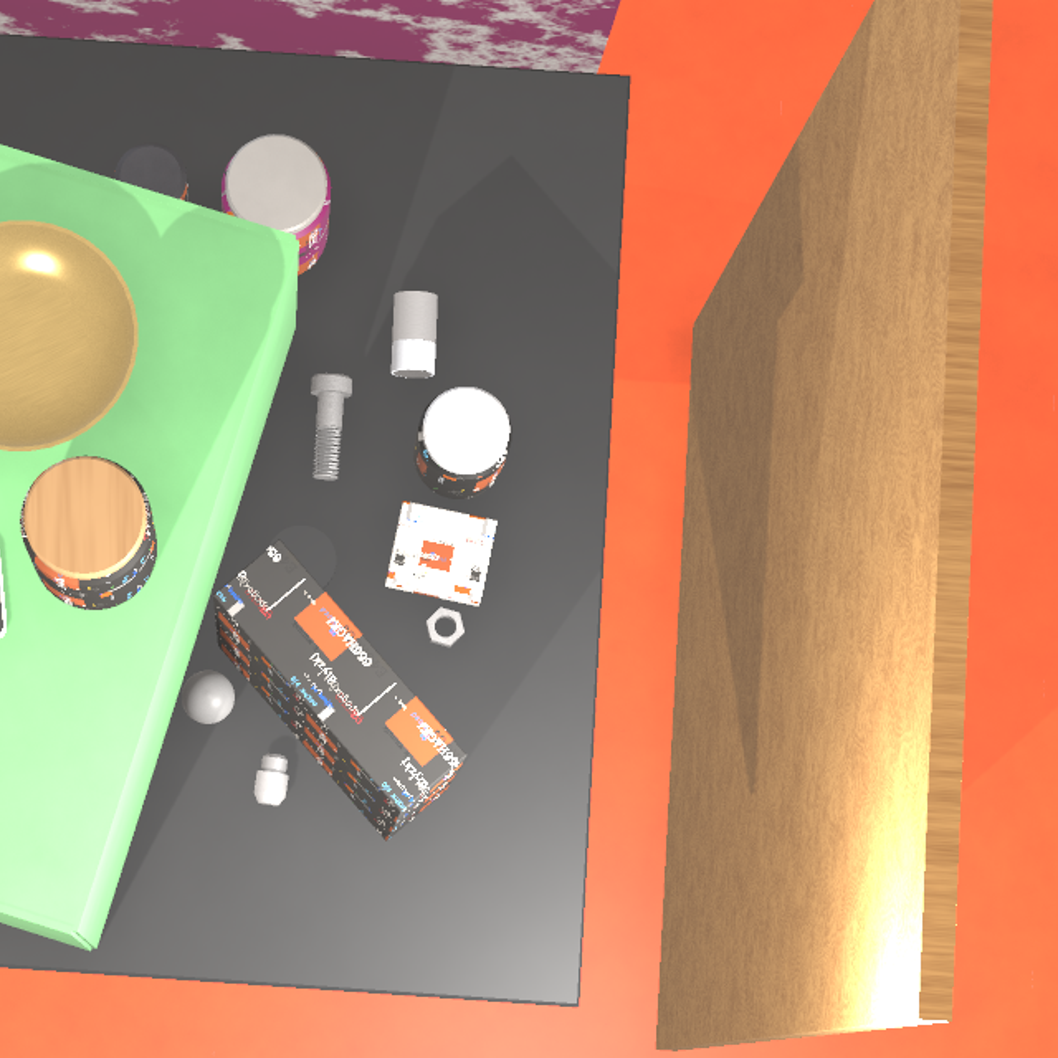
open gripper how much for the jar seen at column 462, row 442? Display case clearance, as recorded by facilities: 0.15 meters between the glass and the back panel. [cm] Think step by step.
Distance ≈ 270.8 cm
Endpoints: (419, 428), (505, 457)
Apparent size = sqrt((505 - 419)^2 + (457 - 428)^2) = 91 px
Focal length ≈ 3720 px
Real size = distance * apparent size / focal length = 270.8 * 91 / 3720 = 6.6 cm
